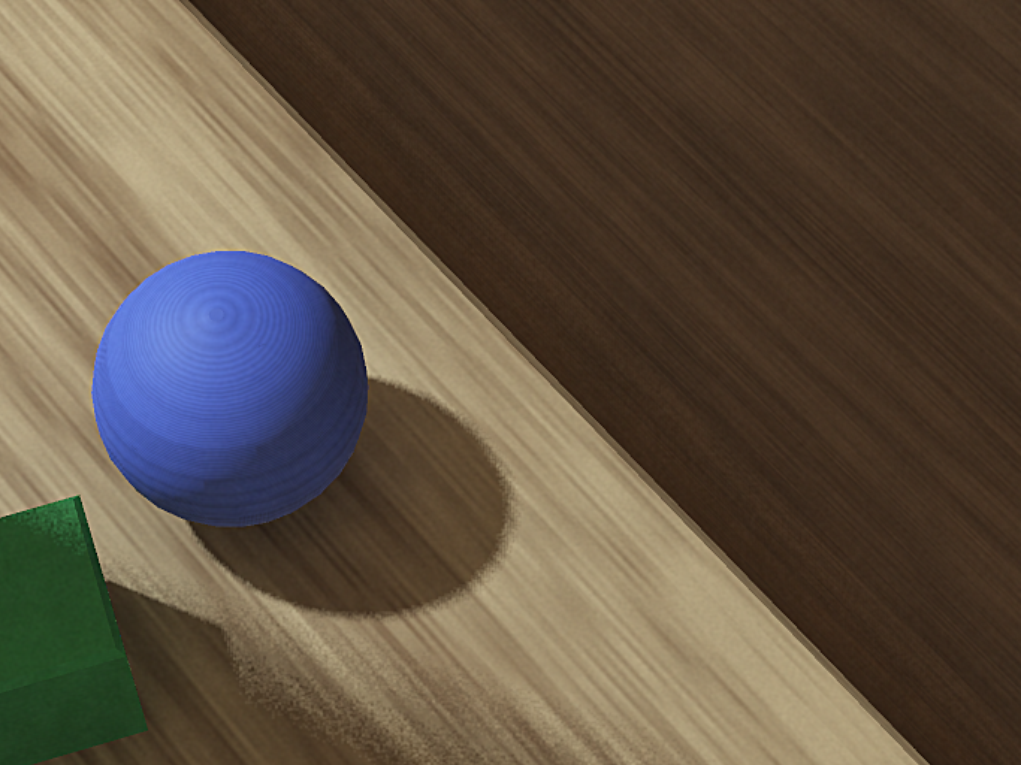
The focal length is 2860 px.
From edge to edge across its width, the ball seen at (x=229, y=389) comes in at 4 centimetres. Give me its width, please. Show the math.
Actual span ≈ 4.0 cm (given)
Answer: 4.0 cm
